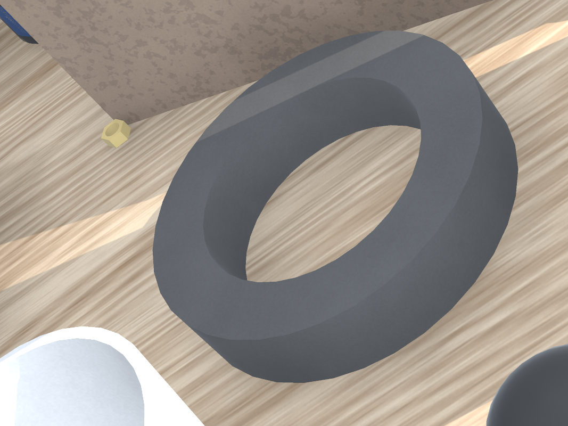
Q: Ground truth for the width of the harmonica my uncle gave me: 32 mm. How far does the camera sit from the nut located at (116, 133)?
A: ~499 mm
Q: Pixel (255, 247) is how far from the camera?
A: ~422 mm
